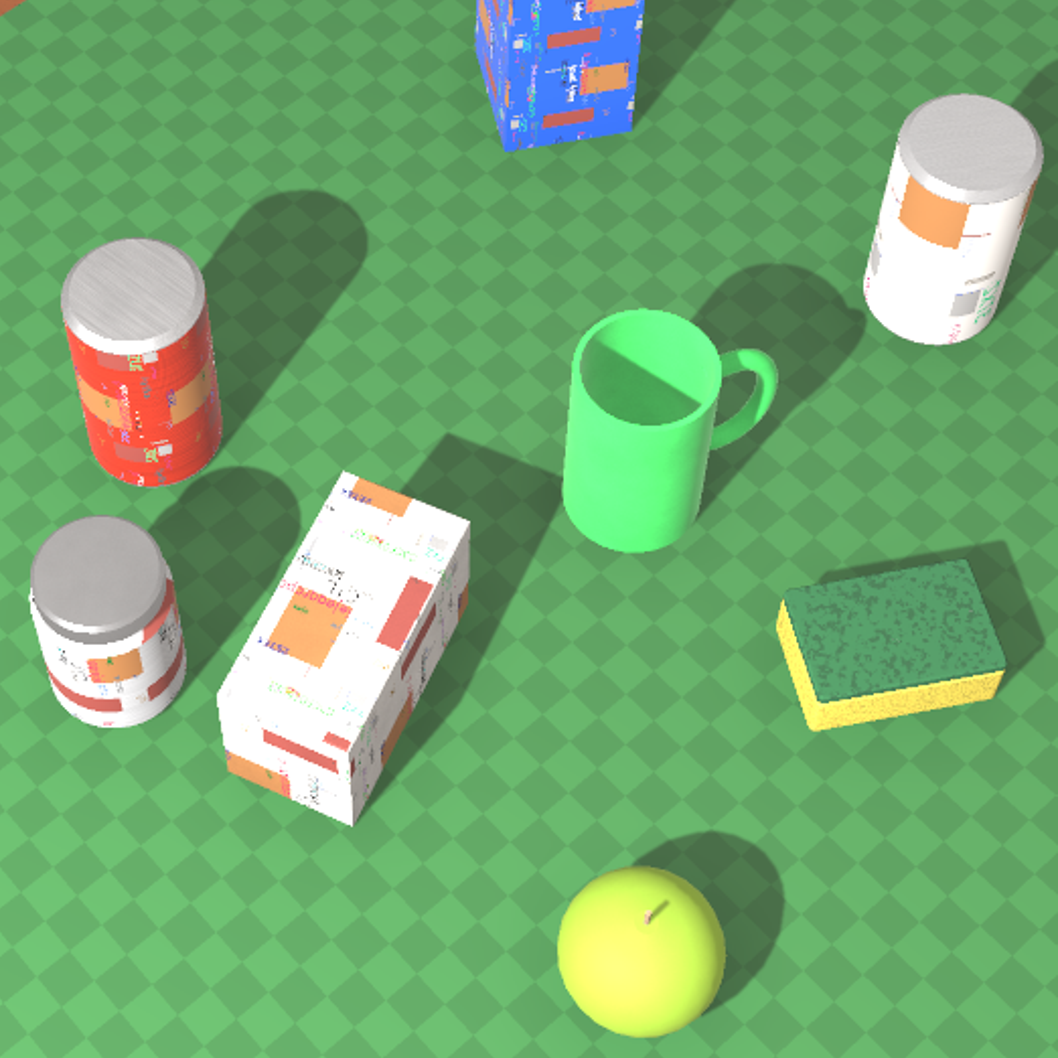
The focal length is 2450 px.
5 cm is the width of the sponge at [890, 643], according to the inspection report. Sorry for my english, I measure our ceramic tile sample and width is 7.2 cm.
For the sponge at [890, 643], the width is 5 cm.
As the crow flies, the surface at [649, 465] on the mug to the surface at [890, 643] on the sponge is 11 cm.
